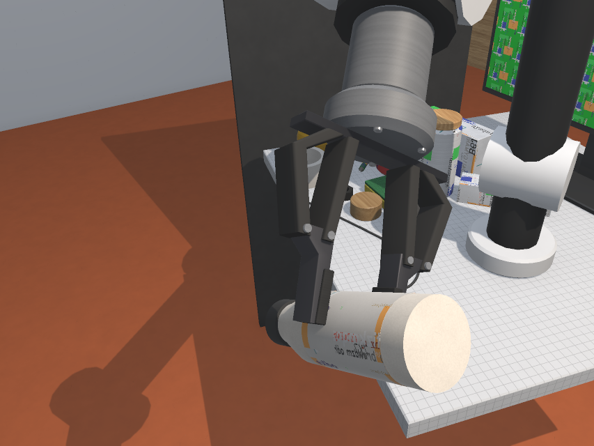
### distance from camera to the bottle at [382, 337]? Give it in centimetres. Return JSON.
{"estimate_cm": 23}

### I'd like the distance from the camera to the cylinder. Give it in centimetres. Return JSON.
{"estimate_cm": 89.2}

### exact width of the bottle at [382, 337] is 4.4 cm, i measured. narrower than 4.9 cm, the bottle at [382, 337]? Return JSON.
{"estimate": true}

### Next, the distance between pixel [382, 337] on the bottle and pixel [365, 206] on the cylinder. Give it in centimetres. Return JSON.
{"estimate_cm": 71.8}

